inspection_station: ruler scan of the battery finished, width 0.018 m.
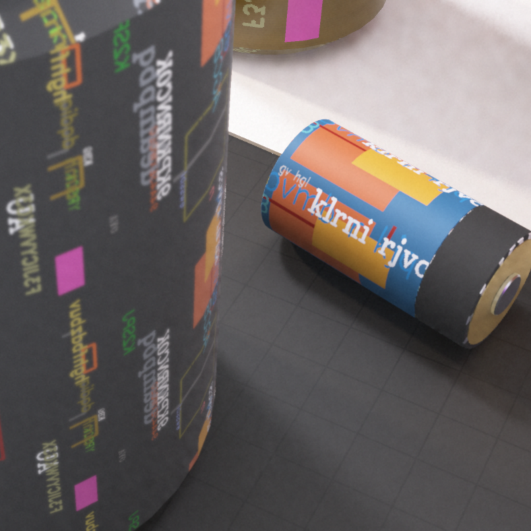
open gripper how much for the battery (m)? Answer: 0.018 m
